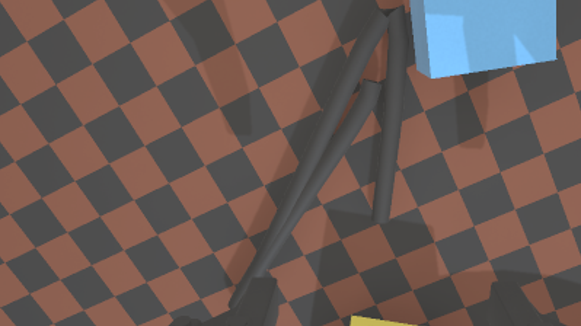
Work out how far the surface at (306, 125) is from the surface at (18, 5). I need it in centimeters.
10.3 cm

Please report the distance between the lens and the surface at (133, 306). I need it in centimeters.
18.3 cm

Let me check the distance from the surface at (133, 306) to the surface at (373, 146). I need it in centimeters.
12 cm

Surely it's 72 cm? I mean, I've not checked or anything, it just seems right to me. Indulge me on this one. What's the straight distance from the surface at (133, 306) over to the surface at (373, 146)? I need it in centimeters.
12 cm

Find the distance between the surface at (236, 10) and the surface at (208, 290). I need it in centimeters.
10.8 cm

